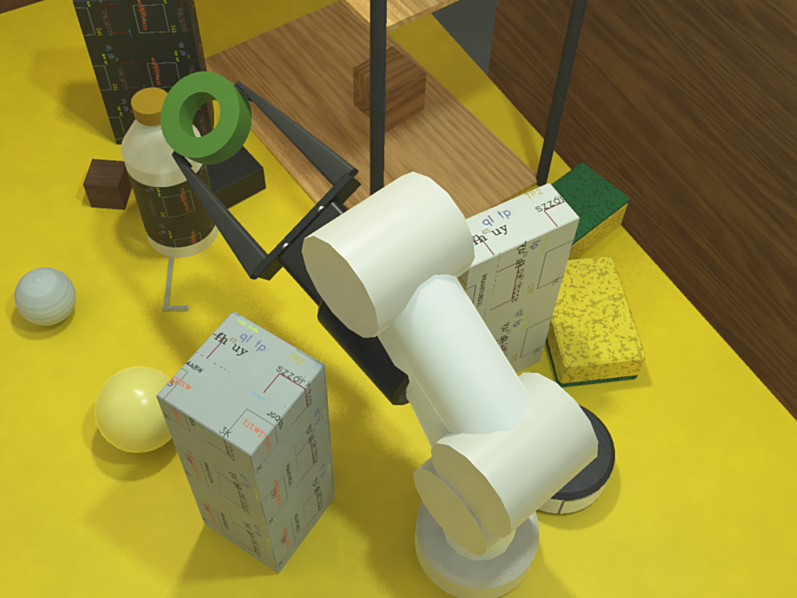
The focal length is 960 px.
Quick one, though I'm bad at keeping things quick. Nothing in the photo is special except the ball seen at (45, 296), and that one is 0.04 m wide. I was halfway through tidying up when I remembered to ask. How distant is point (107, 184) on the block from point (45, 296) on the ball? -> It comes to 0.114 m.
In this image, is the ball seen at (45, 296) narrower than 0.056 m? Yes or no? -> yes
